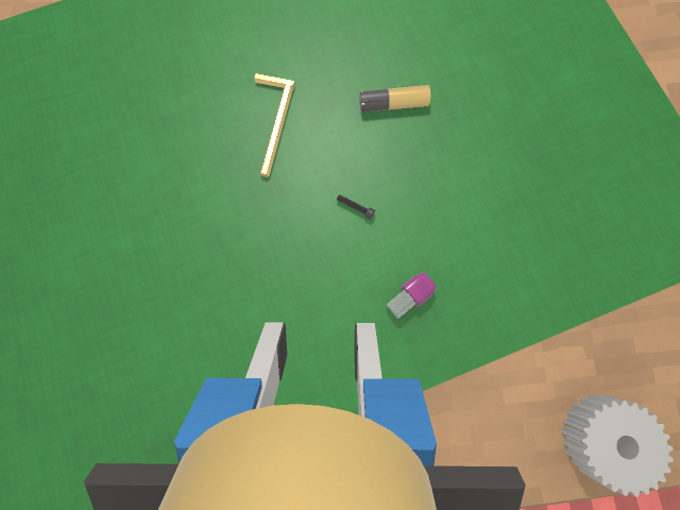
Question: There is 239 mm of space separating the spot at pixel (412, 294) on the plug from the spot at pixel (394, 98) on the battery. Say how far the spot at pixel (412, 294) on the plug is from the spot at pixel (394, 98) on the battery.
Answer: 239 mm

